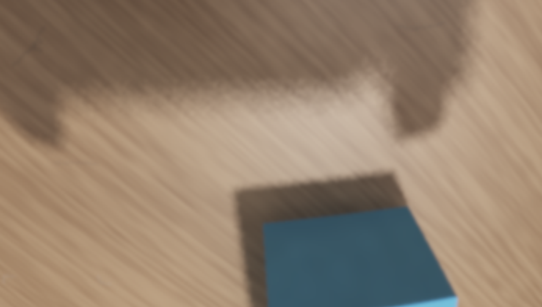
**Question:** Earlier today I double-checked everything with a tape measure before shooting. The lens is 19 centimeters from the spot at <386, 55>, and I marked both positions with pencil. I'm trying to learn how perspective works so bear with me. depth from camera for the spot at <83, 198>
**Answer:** 21 centimeters

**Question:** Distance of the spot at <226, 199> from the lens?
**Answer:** 21 centimeters

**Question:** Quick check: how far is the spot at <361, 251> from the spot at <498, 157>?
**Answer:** 7 centimeters

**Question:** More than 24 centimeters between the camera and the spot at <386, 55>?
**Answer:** no

